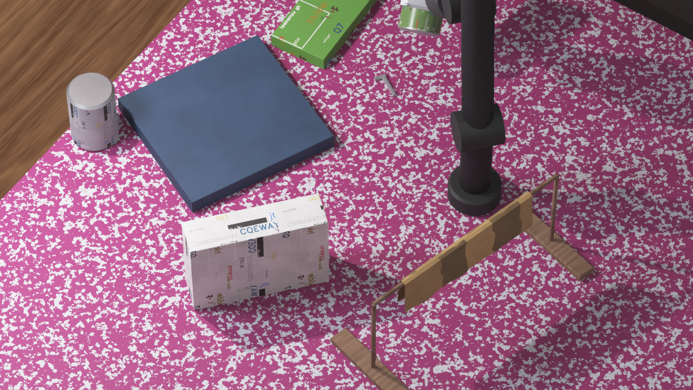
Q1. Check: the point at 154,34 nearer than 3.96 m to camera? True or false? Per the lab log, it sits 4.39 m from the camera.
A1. false

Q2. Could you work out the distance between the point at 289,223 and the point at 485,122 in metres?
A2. 0.24 m

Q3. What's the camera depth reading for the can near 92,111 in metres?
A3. 3.47 m

